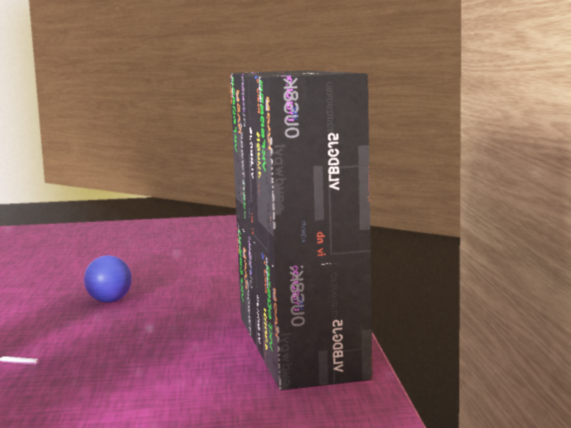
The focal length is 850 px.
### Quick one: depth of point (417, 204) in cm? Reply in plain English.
I'd estimate 378 cm.

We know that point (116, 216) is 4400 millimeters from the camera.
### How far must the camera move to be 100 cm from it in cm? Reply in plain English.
That would be 340 cm.

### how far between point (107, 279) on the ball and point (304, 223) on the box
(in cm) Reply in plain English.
Straight line: 25.5 cm.

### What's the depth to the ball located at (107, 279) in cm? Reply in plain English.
Depth: 69.4 cm.

